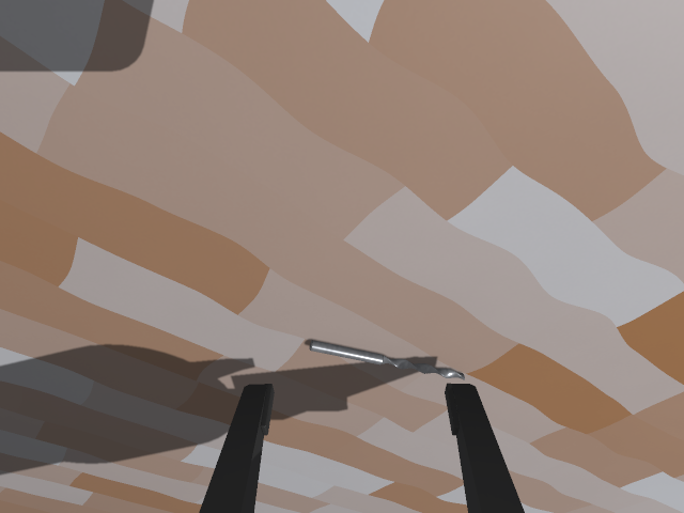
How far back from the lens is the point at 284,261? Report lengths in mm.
About 118 mm.
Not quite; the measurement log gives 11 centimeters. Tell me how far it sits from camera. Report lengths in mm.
110 mm from the camera.
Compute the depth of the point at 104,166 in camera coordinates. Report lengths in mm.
The camera is 93 mm from the point at 104,166.
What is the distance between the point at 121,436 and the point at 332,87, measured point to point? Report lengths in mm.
It comes to 159 mm.
